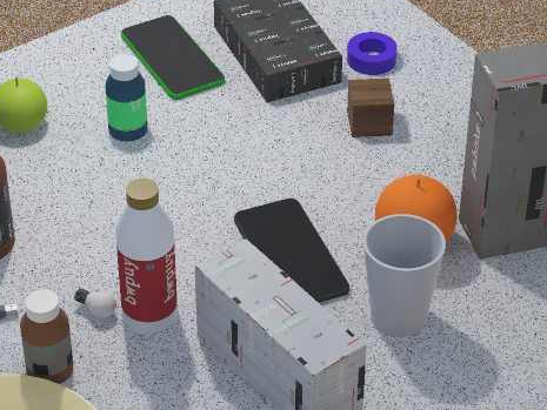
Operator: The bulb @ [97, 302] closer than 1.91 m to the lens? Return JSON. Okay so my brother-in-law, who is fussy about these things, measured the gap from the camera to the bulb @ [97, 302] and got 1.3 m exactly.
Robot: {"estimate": true}
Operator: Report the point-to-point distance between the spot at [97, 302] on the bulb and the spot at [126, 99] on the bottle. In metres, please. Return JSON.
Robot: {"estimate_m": 0.21}
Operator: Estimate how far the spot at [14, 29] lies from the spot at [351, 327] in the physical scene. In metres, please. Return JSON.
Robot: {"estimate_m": 1.25}
